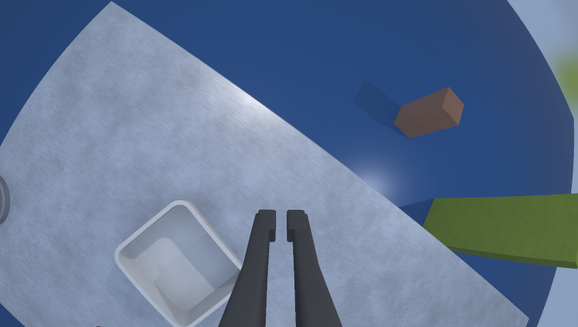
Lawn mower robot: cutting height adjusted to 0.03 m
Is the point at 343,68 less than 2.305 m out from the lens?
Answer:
Yep.
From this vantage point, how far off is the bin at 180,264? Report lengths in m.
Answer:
0.373 m.
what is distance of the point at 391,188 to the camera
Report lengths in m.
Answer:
1.589 m.
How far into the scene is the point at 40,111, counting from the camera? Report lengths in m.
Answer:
0.323 m.
